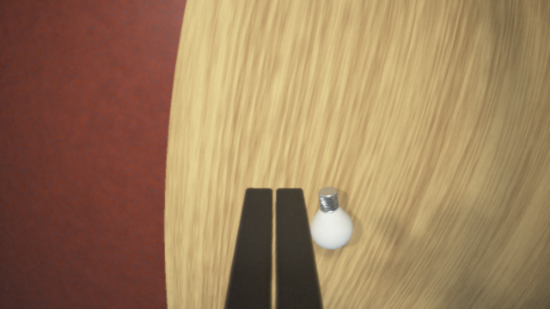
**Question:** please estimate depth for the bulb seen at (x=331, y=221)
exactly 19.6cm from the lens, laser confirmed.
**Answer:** 19.6cm

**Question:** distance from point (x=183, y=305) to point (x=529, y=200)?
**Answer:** ~40.8cm

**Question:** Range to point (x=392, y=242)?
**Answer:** ~24.1cm

